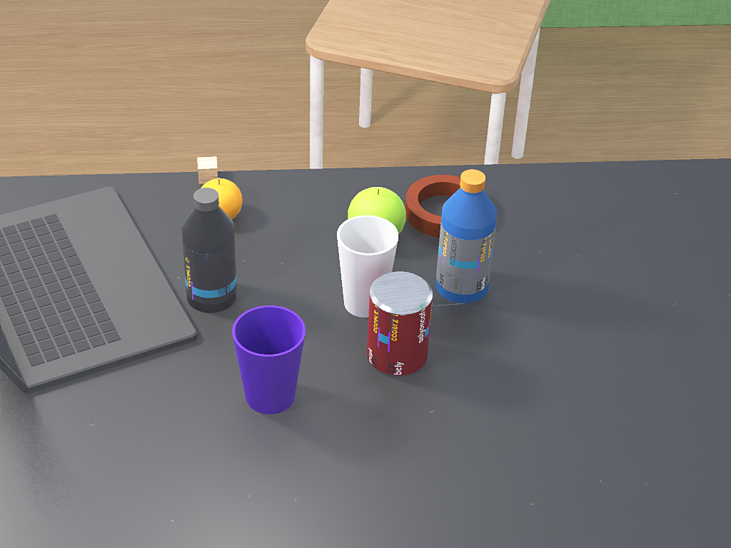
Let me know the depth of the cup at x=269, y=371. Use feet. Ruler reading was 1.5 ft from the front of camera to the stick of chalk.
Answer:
5.1 ft.
